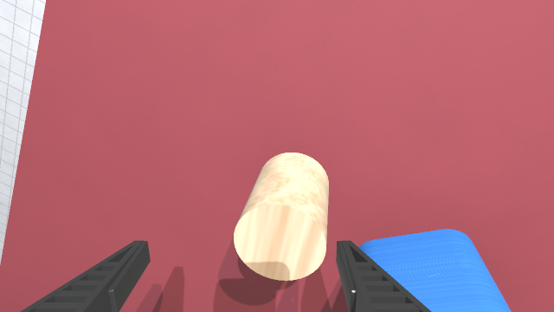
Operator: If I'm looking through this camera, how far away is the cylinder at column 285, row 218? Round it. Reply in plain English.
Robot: The camera is separated from the cylinder at column 285, row 218 by 12 centimeters.
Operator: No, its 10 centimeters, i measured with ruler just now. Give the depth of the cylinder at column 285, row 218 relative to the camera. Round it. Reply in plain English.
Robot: The distance from the camera to the cylinder at column 285, row 218 is 10 centimeters.
